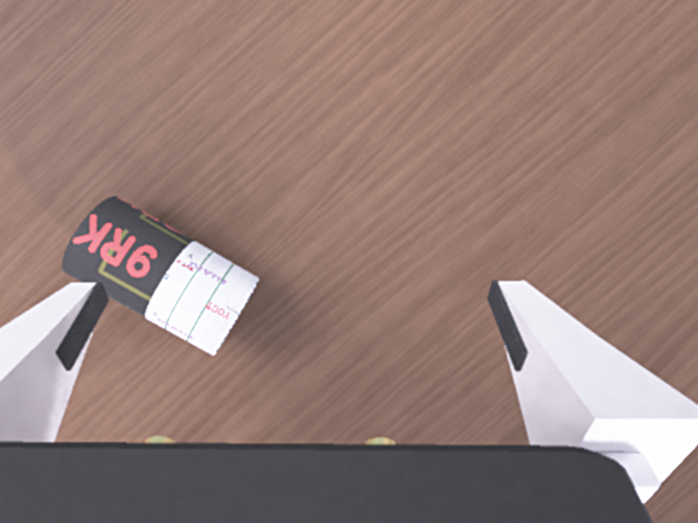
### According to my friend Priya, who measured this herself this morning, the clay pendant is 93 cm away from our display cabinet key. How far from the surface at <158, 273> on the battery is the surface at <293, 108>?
That's roughly 8.4 cm.

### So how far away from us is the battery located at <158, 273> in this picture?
It's 14.9 cm away.

